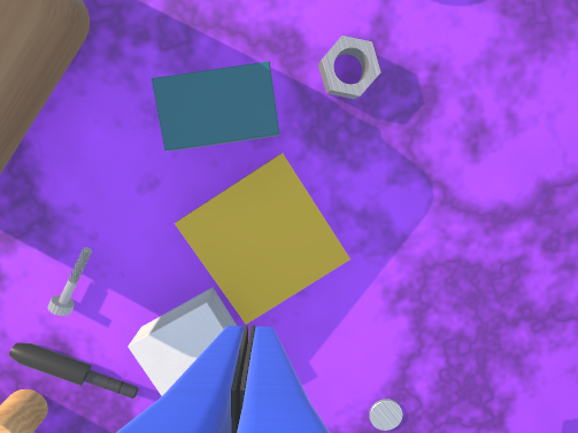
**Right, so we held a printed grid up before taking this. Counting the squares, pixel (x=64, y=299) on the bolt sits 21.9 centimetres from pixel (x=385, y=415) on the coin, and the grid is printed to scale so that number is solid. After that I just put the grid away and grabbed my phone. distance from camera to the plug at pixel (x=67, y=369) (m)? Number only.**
0.238

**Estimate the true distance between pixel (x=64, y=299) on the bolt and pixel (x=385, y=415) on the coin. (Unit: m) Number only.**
0.219

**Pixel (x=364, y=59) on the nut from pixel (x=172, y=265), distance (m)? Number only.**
0.167

